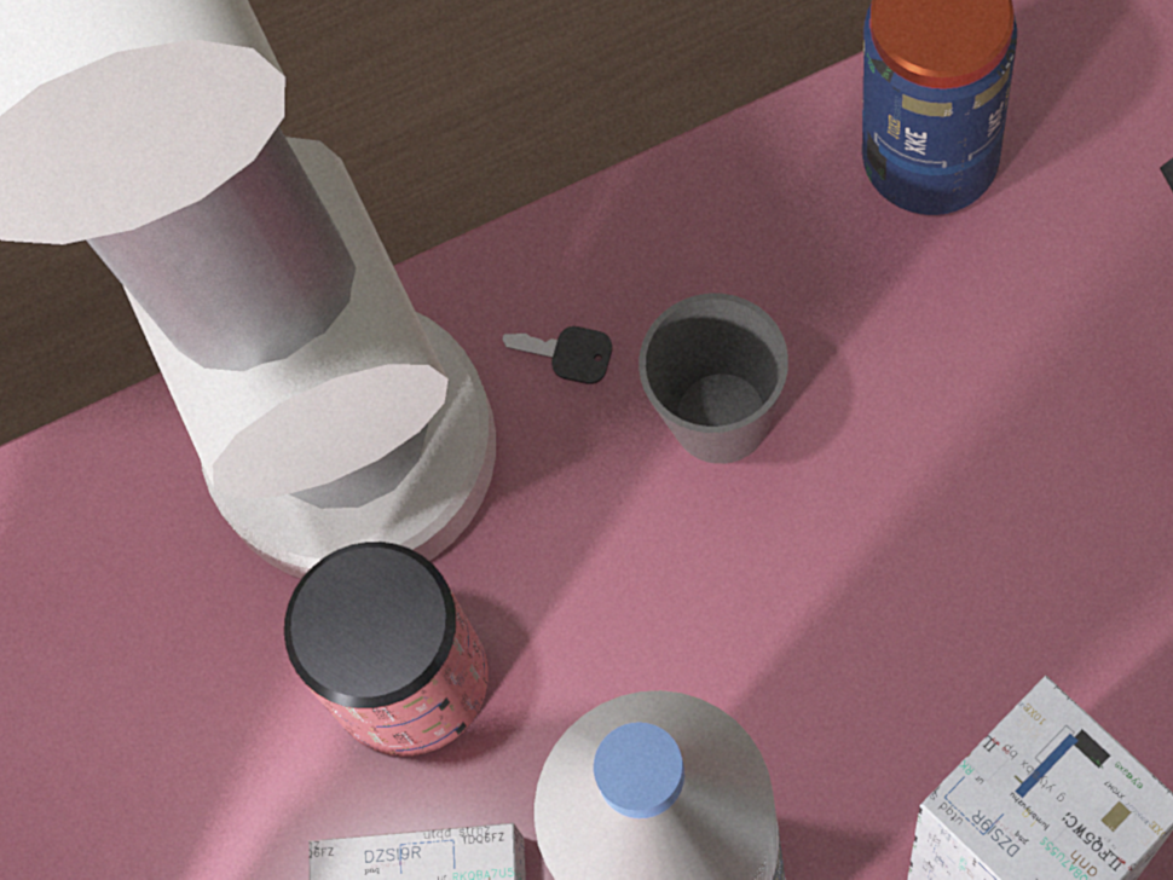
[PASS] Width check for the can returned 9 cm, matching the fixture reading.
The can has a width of 9 cm.
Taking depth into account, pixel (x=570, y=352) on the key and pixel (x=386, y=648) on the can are 27 cm apart.
